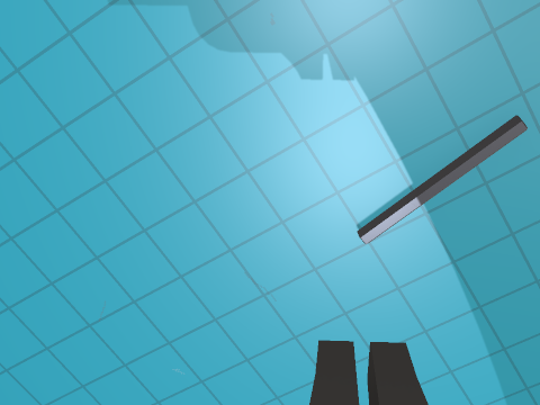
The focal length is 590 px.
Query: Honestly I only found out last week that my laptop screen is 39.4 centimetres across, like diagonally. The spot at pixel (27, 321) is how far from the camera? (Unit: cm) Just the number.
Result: 25.1
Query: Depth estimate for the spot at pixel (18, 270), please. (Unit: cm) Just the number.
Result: 24
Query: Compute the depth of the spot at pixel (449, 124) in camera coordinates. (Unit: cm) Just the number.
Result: 20
